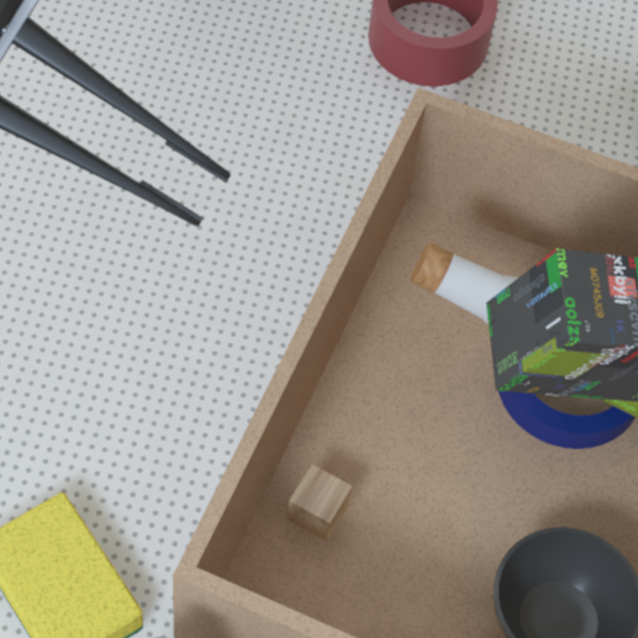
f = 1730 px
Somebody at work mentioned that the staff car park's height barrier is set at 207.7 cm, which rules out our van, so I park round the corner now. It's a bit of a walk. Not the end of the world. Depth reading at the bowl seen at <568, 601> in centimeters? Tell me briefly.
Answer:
It's 115.5 cm away.
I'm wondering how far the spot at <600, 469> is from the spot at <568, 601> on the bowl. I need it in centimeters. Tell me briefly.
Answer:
It's about 10.2 cm.
